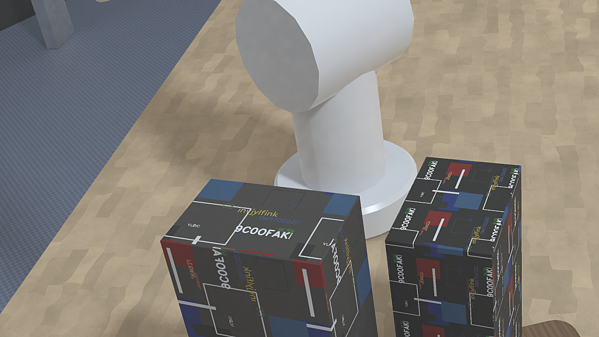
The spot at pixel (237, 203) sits 50.5 centimetres from the camera.
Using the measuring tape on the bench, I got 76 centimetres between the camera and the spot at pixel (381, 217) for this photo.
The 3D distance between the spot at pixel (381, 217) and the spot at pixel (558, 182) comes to 18.1 centimetres.
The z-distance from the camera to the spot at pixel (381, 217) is 76 centimetres.
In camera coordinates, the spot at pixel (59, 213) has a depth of 216 centimetres.
